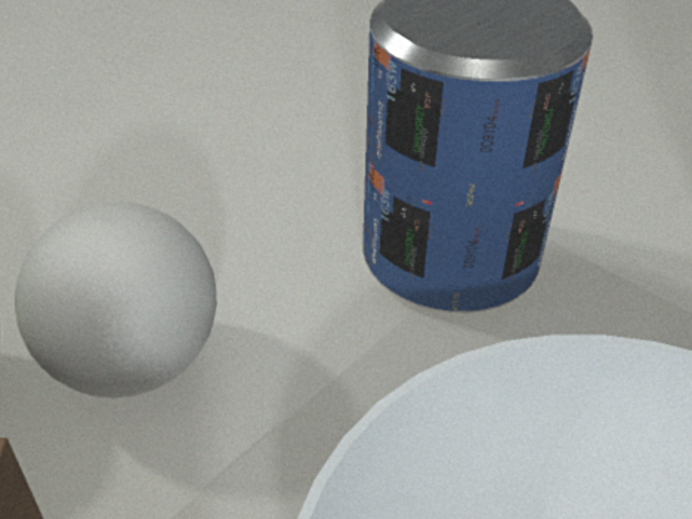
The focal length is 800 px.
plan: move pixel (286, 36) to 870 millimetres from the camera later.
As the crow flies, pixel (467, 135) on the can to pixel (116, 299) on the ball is 121 millimetres.
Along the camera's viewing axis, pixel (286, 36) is 489 millimetres out.
